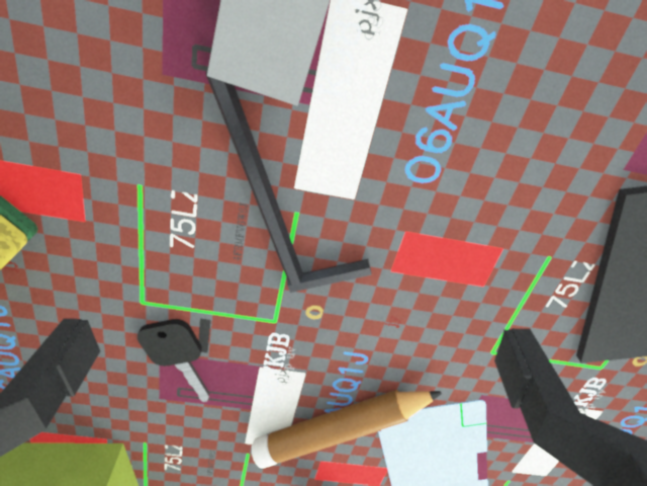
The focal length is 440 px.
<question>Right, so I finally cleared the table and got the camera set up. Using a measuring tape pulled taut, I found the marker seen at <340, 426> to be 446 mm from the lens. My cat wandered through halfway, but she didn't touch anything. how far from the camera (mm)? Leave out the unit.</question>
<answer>446</answer>
